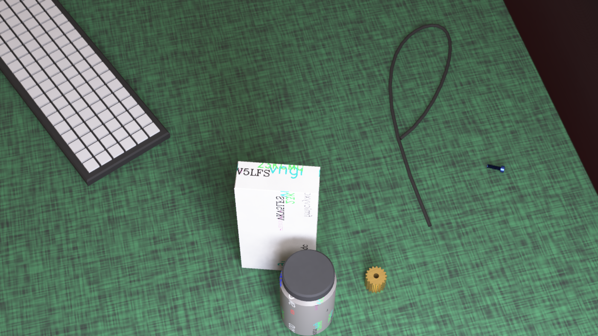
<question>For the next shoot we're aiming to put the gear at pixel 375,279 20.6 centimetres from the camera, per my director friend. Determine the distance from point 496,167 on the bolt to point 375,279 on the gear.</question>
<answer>24.5 centimetres</answer>
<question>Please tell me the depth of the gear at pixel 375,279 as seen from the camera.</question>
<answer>115.5 centimetres</answer>
